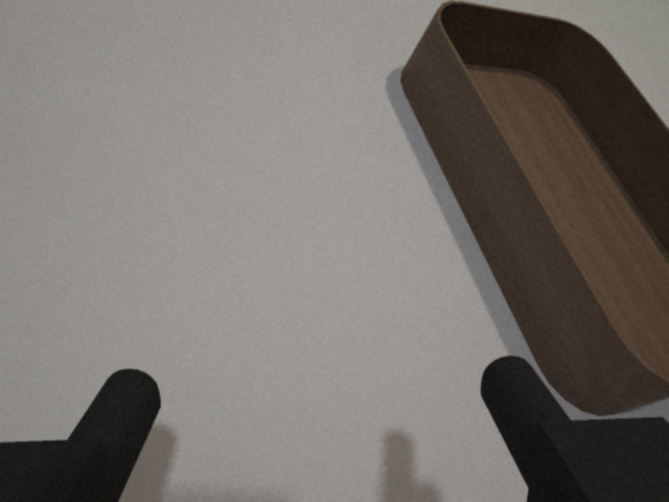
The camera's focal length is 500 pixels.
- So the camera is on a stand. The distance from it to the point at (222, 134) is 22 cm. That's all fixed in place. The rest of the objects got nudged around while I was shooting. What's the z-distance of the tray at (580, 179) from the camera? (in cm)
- About 29.8 centimeters
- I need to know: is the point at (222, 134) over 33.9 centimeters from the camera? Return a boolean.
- False
